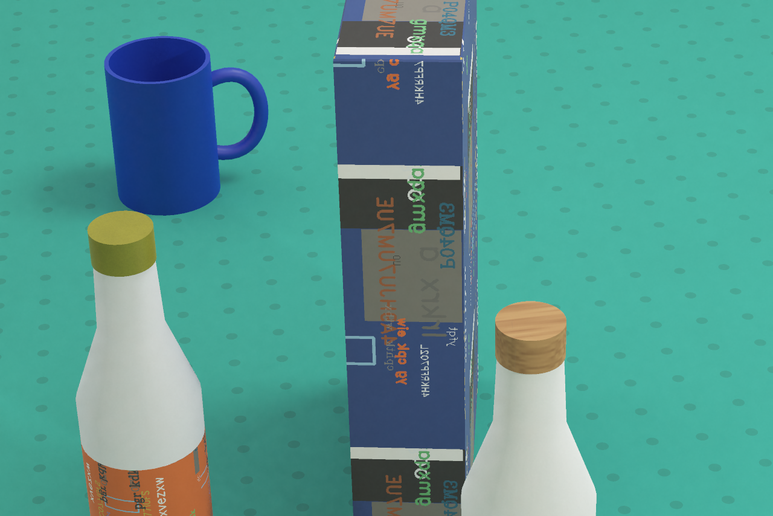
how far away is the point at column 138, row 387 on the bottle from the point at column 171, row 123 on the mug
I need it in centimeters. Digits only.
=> 43
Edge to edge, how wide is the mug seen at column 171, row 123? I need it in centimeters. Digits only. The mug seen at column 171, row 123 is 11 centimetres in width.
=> 11
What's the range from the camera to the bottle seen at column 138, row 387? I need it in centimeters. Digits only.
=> 101
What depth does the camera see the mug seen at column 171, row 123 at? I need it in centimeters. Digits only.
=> 143
